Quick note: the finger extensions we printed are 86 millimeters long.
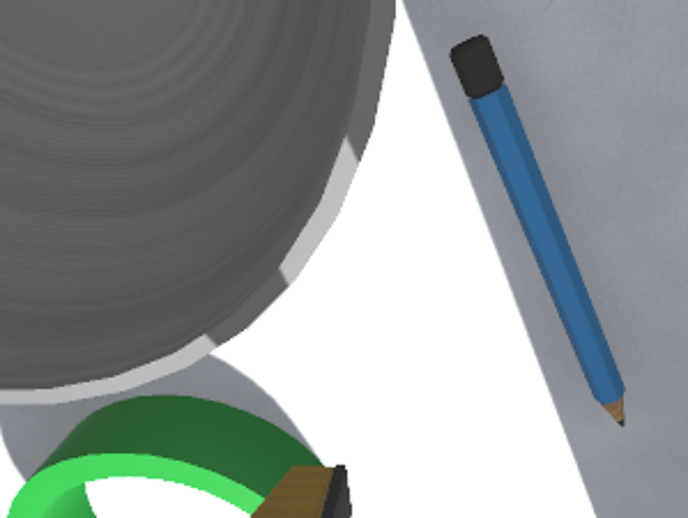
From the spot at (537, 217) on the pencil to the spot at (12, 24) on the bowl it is 114 millimeters.
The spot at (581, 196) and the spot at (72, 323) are 106 millimeters apart.
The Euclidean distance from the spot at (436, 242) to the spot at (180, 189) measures 56 millimeters.
